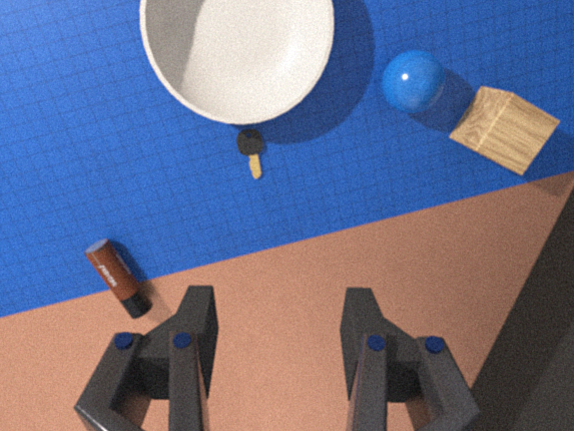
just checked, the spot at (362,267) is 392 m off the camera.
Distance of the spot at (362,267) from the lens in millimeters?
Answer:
Roughly 392 millimetres. The 392 m figure must have the wrong number or unit.
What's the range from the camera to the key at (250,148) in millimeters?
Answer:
337 millimetres
